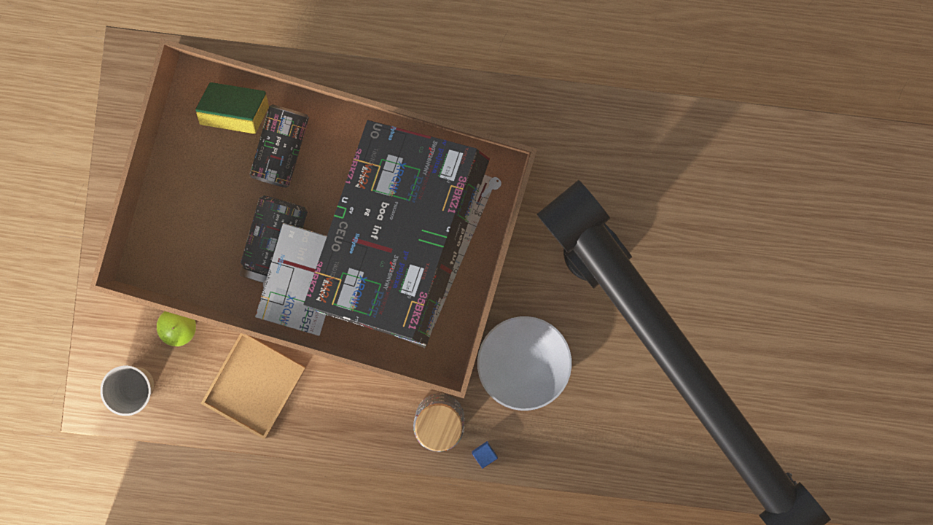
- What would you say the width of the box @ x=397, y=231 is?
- 0.2 meters
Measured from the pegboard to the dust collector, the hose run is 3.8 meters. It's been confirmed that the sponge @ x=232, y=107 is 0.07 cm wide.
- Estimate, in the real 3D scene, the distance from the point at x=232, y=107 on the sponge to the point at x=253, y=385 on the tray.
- 0.45 meters
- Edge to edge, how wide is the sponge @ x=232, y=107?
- About 0.07 meters, going by the photo. Is 0.07 cm a typo?
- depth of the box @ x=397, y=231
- 2.95 meters
